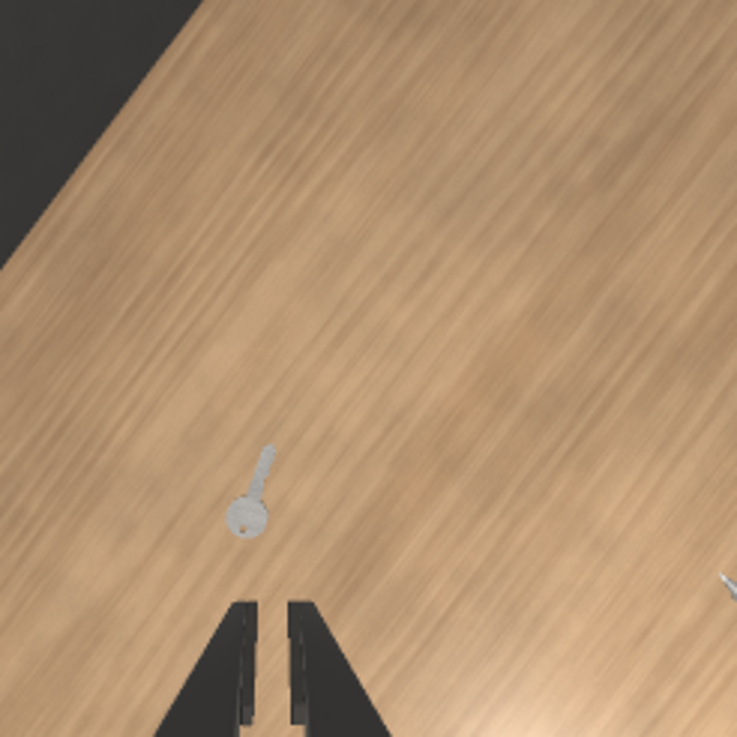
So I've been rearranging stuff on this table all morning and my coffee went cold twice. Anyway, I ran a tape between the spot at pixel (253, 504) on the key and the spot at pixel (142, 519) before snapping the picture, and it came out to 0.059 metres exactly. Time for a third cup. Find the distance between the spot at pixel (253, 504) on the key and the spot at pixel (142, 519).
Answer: 0.059 metres
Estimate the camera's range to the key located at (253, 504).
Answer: 0.287 metres
